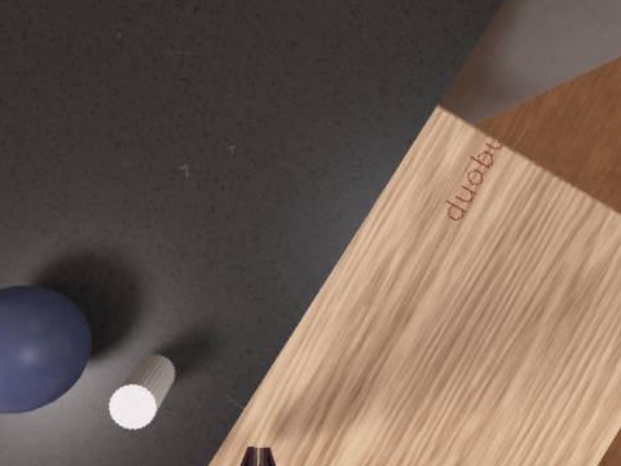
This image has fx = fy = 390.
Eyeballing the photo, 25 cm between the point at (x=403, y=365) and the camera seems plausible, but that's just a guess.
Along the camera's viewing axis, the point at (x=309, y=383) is 16.8 cm out.
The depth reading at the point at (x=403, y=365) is 17.4 cm.
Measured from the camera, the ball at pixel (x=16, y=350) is 11.1 cm away.
